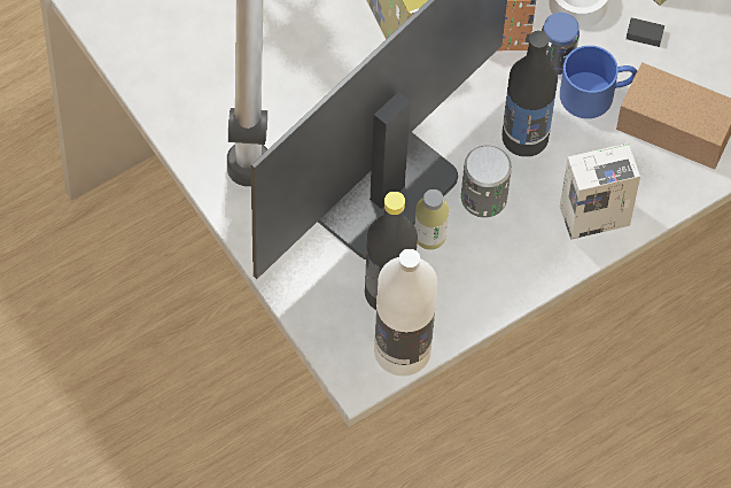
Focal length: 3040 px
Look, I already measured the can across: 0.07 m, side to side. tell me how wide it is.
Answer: 0.07 m.
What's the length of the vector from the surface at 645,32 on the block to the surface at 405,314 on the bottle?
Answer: Roughly 0.74 m.
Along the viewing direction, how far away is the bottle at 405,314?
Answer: Roughly 4.4 m.
